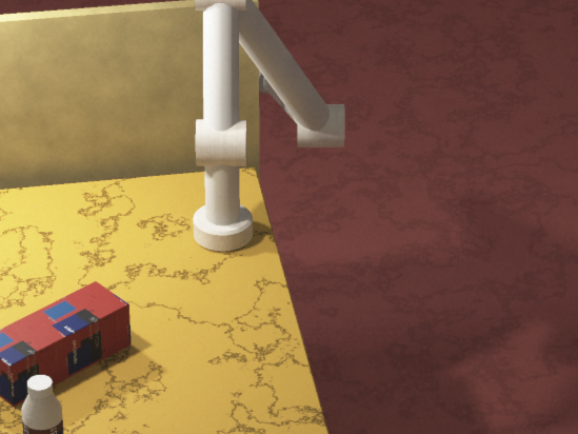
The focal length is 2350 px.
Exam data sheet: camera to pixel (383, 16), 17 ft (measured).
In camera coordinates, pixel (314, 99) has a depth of 11.2 ft.
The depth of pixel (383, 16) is 17 ft.
